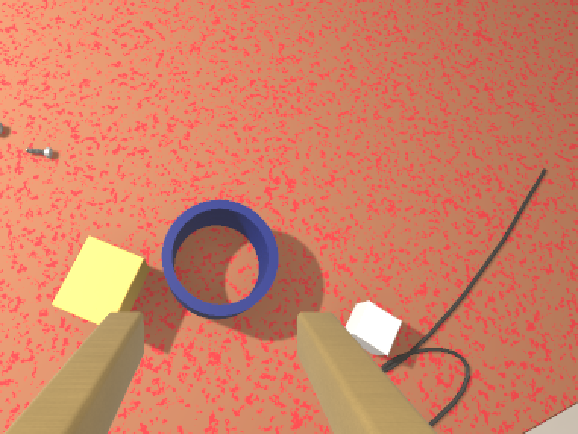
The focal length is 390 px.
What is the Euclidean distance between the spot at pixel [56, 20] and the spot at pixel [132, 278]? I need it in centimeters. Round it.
31 cm

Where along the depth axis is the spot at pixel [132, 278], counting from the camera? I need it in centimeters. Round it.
28 cm

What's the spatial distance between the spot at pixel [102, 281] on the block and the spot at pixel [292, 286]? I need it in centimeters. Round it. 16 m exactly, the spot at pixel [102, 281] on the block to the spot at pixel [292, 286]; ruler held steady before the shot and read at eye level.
Roughly 16 cm. The 16 m figure must have the wrong number or unit.

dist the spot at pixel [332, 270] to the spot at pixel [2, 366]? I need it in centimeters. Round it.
29 cm

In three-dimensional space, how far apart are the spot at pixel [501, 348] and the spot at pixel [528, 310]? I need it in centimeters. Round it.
5 cm

